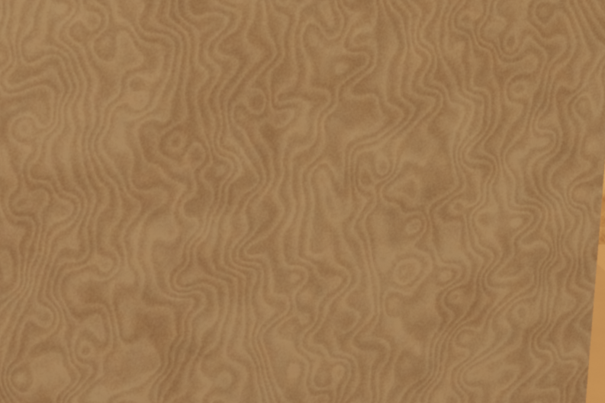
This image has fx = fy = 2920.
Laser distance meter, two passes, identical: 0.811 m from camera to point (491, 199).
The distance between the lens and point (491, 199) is 0.811 m.
